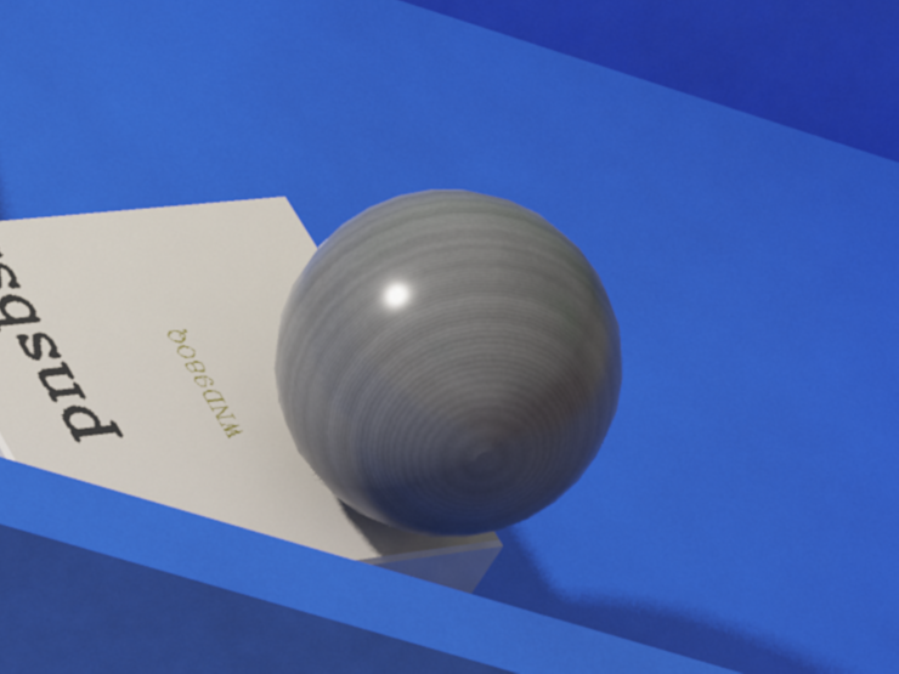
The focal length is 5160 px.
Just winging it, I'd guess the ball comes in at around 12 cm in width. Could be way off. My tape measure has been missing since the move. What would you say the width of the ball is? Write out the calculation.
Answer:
Distance ~ 83.2 cm
Edges: (275, 363), (621, 363)
Span in pixels = 621 - 275 = 346 px
Real span = distance * span in pixels / focal length = 83.2 * 346 / 5160 = 5.6 cm
